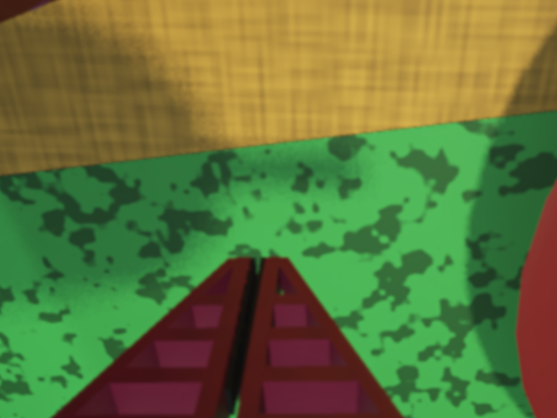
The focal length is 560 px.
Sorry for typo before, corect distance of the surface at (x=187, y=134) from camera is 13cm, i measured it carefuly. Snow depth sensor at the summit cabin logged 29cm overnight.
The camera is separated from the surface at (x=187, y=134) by 13cm.
